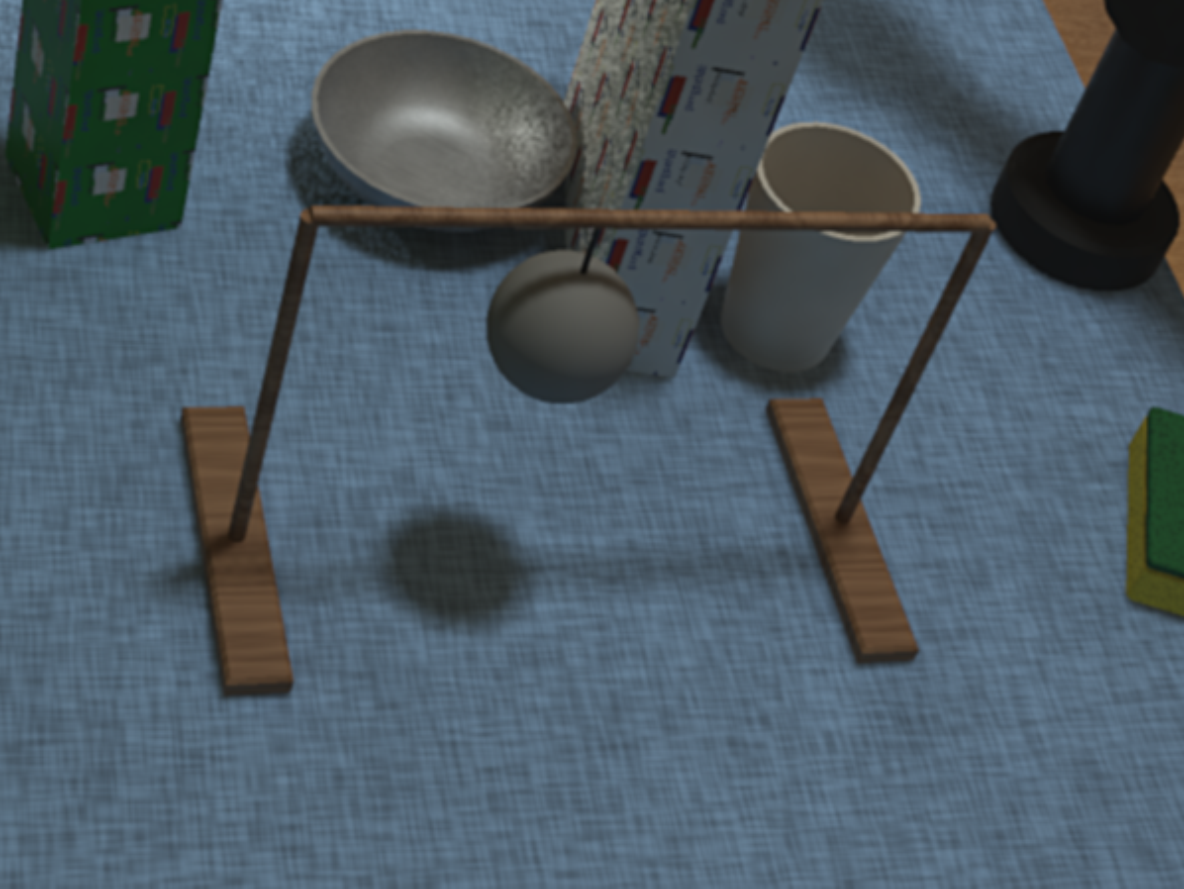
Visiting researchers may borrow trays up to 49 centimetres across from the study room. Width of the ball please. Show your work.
Distance ≈ 106.7 cm
Endpoints: (486, 327), (638, 327)
Apparent size = 638 - 486 = 152 px
Focal length ≈ 2500 px
True size = distance · apparent size / focal length = 106.7 · 152 / 2500 = 6.5 cm
